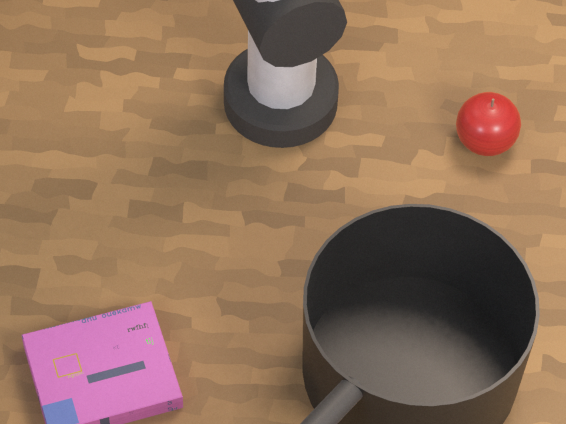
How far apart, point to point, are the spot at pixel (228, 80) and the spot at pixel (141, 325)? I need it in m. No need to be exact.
0.3 m
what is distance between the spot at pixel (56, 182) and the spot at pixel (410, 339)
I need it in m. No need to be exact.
0.4 m
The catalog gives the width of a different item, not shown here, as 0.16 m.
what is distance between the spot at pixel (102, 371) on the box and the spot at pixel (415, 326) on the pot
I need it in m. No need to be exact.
0.3 m
